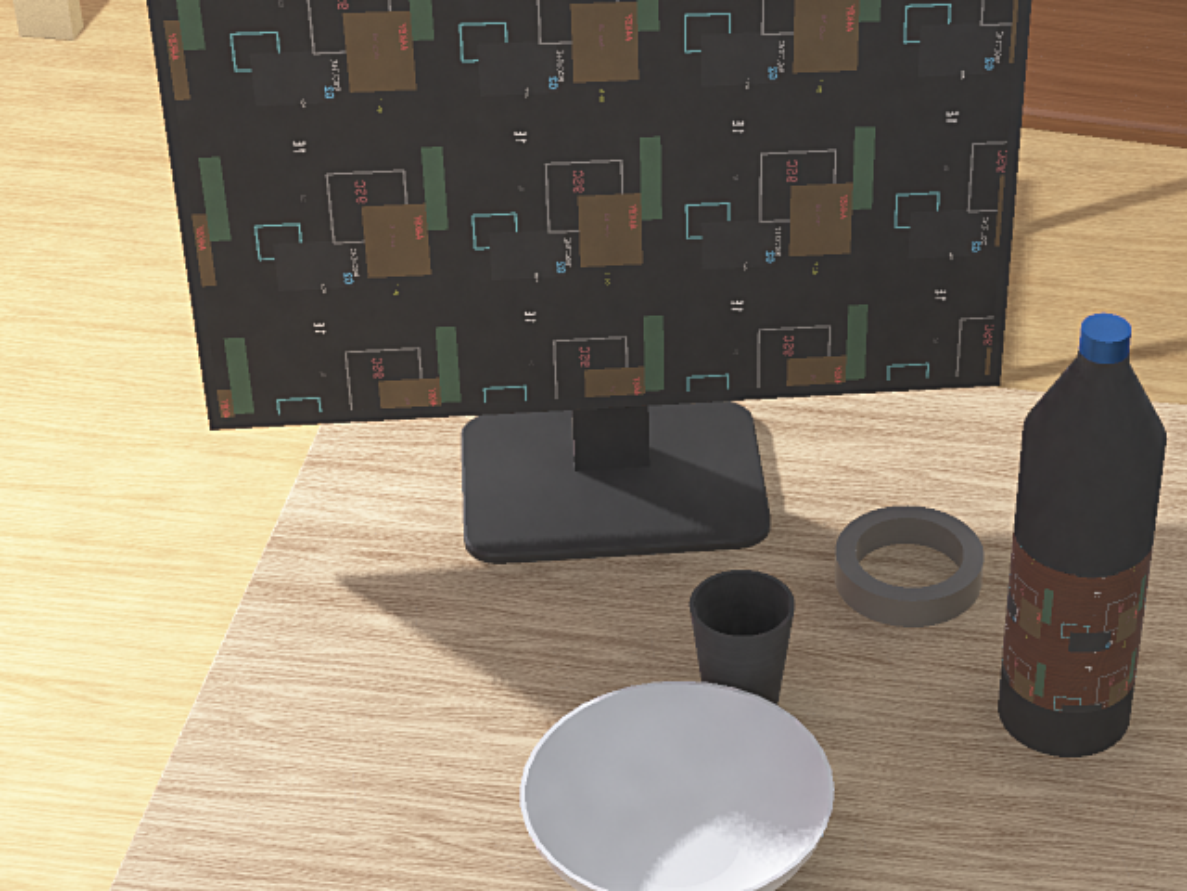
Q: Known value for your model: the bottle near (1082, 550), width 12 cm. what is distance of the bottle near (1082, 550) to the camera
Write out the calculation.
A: True size = 12.0 cm, as given
Opposite edges: (1012, 528), (1153, 542)
Size in the image = √((1153 - 1012)² + (542 - 528)²) = 142 px
Focal length ≈ 2620 px
Depth = focal length · true size / size in the image = 2620 · 12.0 / 142 = 221.4 cm
